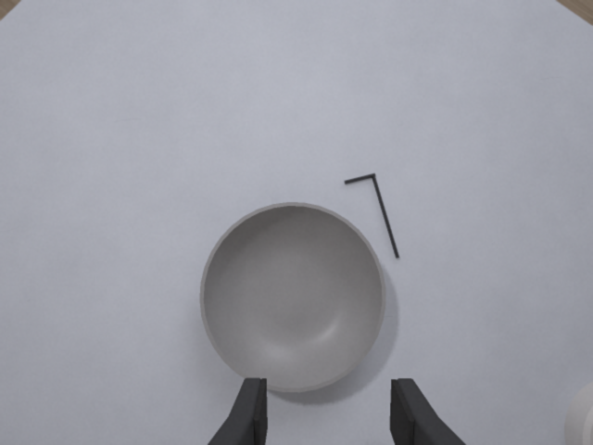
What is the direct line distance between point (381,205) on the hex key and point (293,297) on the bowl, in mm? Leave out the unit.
109
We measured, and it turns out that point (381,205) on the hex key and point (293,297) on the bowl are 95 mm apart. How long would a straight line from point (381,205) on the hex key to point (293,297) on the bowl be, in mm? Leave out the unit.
95
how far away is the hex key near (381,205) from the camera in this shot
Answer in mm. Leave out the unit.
252
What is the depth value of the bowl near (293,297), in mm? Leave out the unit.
240
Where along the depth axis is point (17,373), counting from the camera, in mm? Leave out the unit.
230
